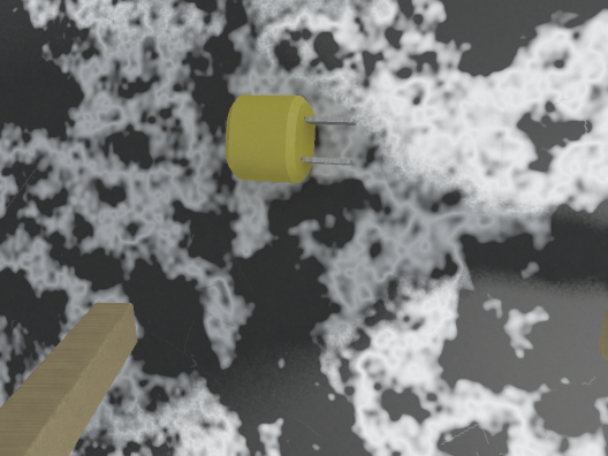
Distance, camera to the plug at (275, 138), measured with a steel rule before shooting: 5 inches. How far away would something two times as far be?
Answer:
Going by the figure you gave, it's 10 inches.
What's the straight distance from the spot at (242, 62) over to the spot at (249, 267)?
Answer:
The vector from the spot at (242, 62) to the spot at (249, 267) has a length of 2.3 inches.
